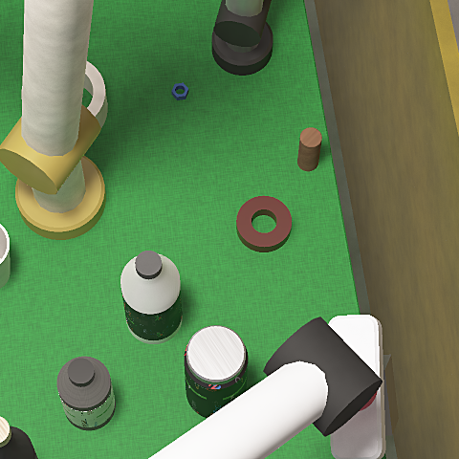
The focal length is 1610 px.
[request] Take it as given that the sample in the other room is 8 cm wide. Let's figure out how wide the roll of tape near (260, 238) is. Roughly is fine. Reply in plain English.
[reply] The width of the roll of tape near (260, 238) is 7 cm.
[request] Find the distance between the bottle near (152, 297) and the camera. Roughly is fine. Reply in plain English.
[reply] Relative to the camera, the bottle near (152, 297) sits at a depth of 184 cm.
